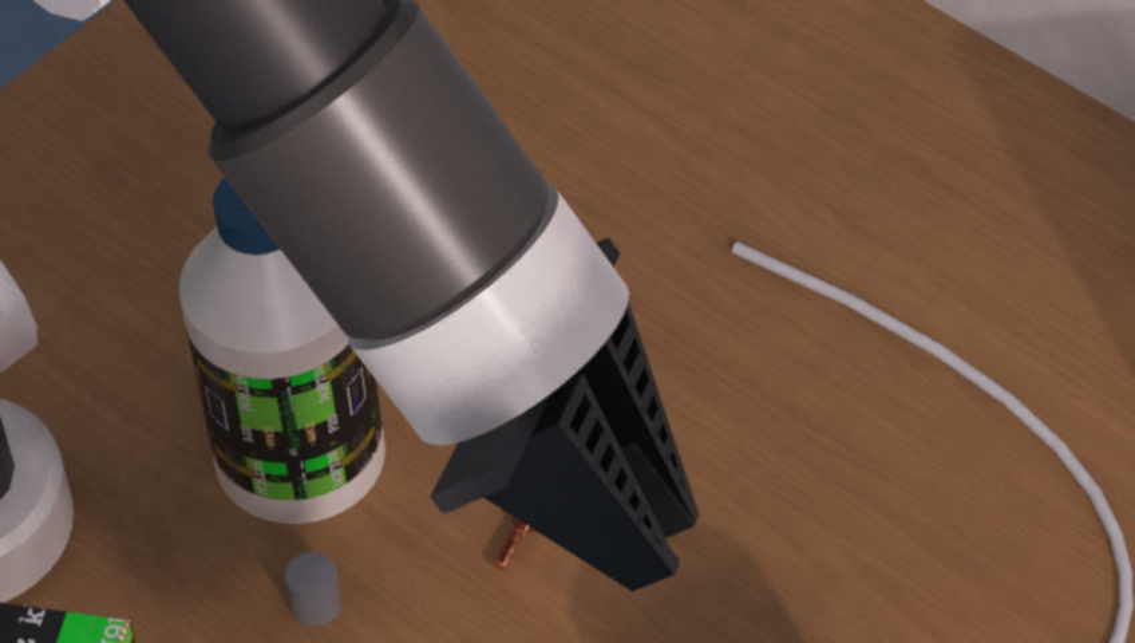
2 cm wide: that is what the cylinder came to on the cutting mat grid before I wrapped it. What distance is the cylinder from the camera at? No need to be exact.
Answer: 134 cm
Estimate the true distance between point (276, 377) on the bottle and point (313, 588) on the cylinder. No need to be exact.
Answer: 9 cm
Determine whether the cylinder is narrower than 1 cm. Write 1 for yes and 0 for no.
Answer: 0
